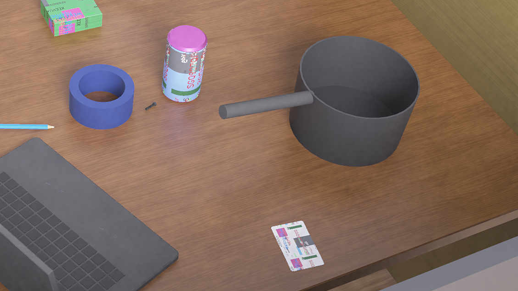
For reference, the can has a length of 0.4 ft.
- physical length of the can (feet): 0.4
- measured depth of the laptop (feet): 4.3
